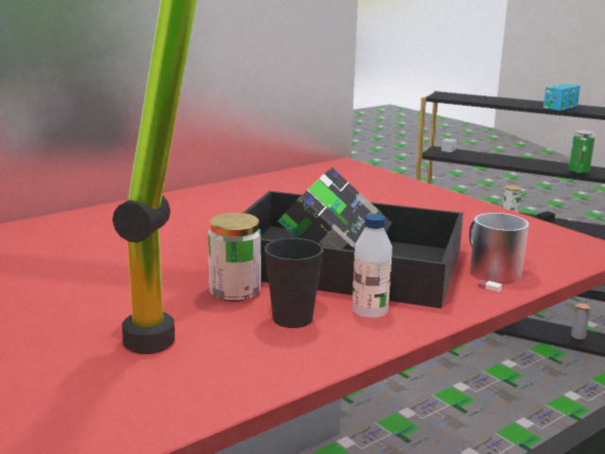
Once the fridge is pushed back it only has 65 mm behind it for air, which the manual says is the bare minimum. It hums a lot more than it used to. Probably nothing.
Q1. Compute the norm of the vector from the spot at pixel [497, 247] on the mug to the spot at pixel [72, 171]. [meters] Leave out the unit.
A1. 0.872

